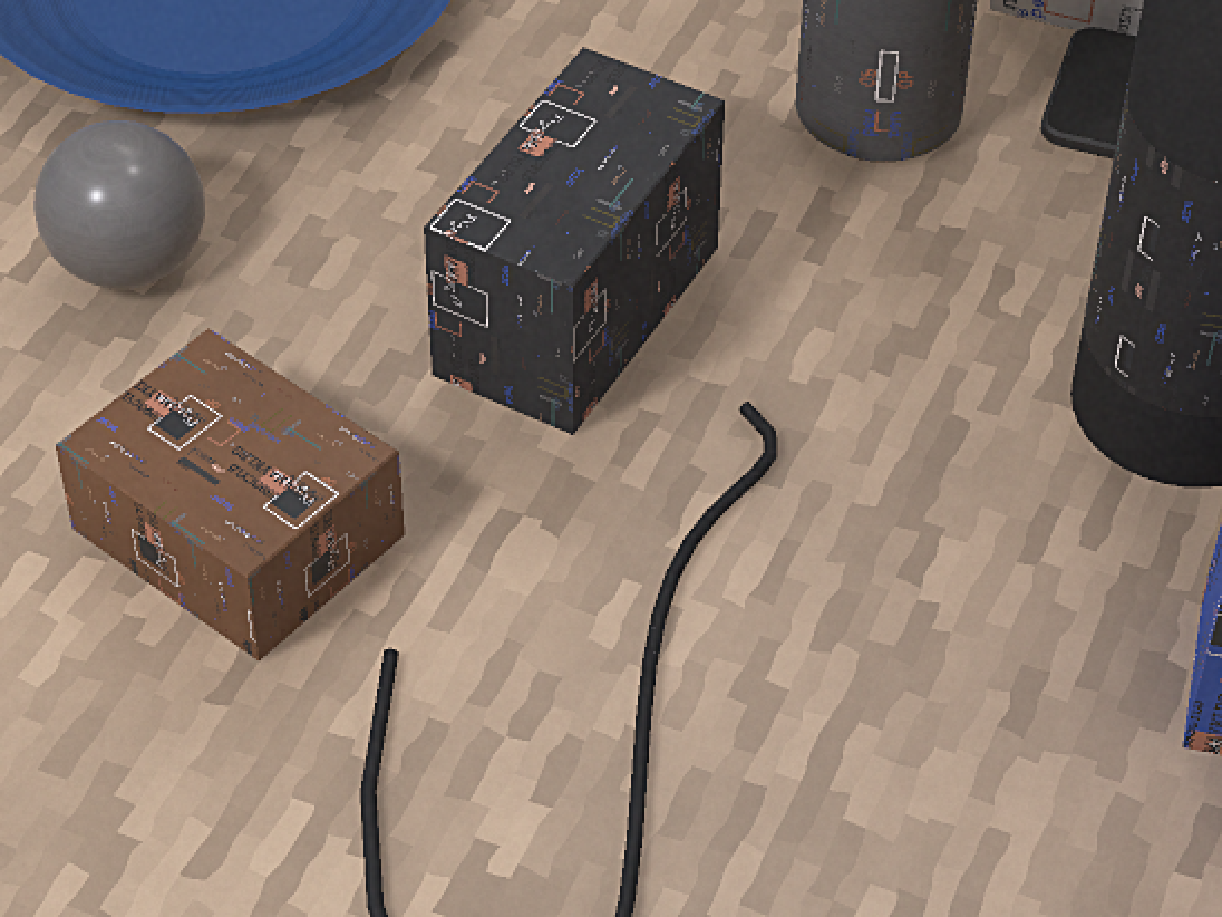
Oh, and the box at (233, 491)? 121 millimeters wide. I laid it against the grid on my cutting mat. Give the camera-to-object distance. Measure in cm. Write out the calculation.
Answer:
Real span = 12.1 cm, as given
Edges: (111, 402), (355, 575)
Span in pixels = sqrt((355 - 111)^2 + (575 - 402)^2) = 299 px
Focal length: about 2810 px
Depth = focal length * real span / span in pixels = 2810 * 12.1 / 299 = 113.7 cm
